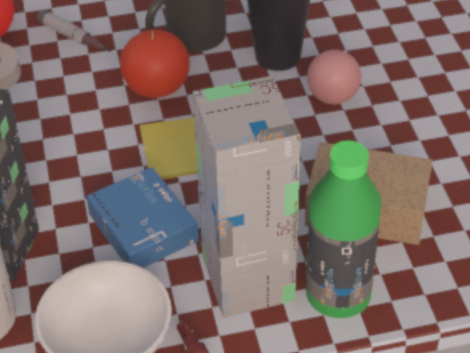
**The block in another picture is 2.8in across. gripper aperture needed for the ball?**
2.2in

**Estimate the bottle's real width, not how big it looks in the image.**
2.2in

